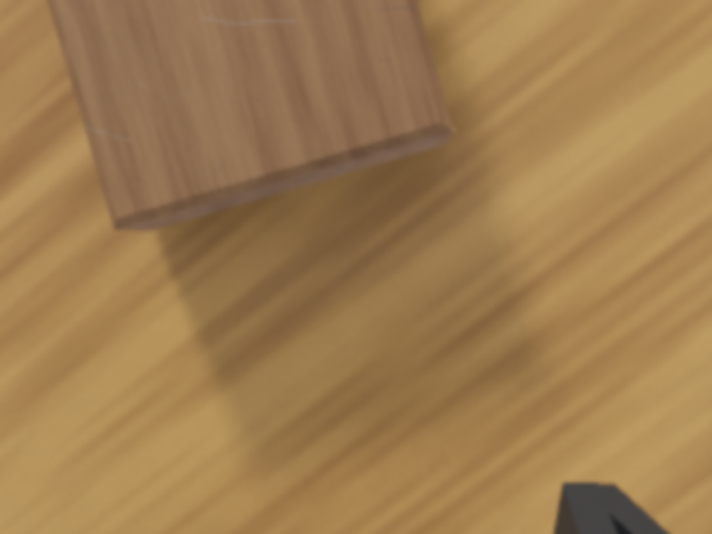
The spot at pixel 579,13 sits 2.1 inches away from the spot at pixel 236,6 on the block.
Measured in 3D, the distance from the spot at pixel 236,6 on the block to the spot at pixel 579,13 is 2.1 inches.
